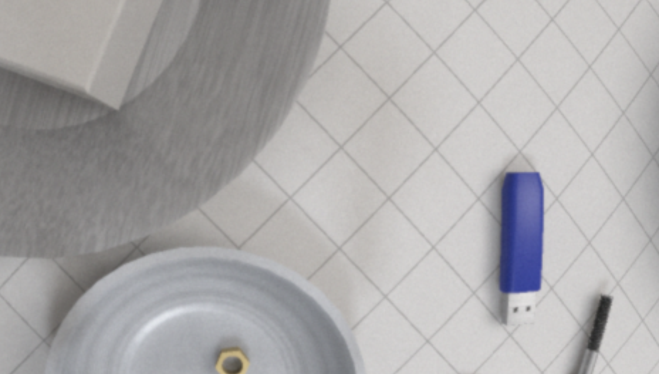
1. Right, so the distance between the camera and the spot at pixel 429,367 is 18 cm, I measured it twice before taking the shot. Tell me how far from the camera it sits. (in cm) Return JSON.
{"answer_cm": 18}
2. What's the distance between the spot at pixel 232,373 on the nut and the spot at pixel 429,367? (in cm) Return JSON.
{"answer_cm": 6.4}
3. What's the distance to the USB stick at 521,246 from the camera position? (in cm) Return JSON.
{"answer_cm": 17.6}
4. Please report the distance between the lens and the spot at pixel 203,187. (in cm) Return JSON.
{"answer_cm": 14.9}
